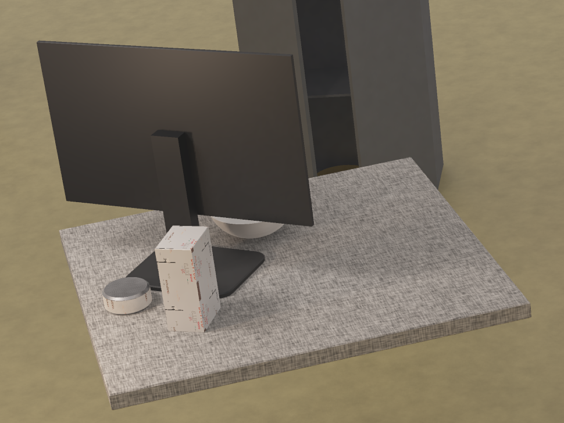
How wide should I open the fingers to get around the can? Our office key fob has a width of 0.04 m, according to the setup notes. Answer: About 0.08 m.
